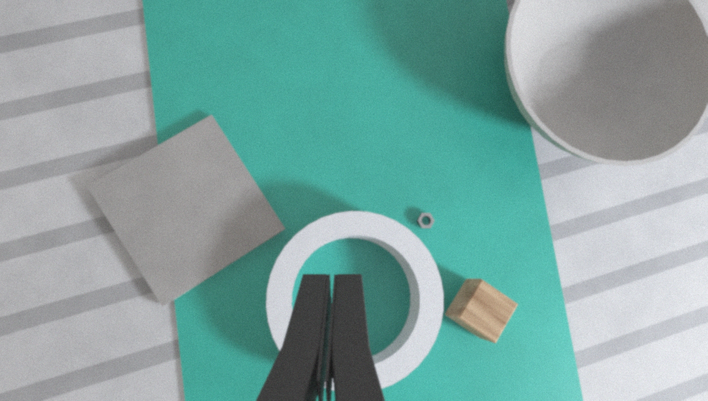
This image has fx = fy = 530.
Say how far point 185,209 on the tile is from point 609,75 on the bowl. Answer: approximately 0.303 m
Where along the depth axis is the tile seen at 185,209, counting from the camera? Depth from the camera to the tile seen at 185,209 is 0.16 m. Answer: 0.16 m
